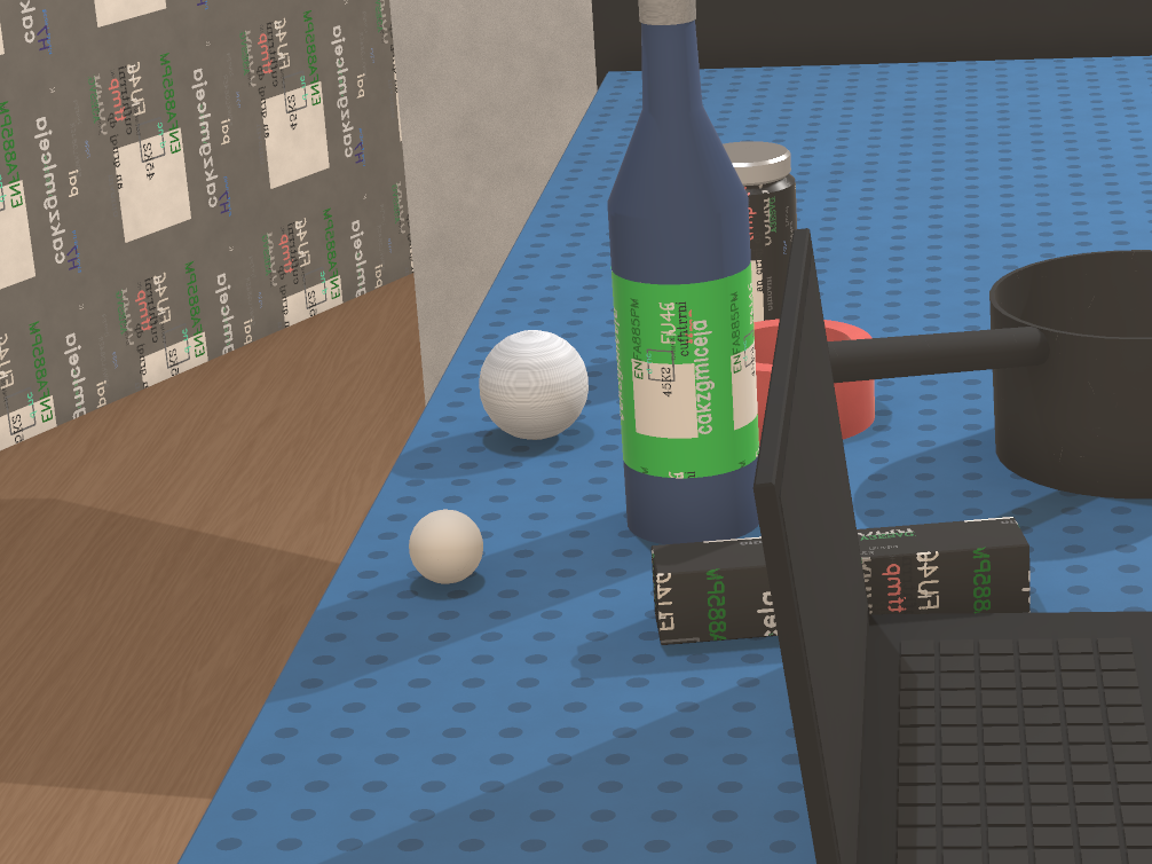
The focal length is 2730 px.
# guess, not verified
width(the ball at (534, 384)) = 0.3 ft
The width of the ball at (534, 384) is 0.2 ft.
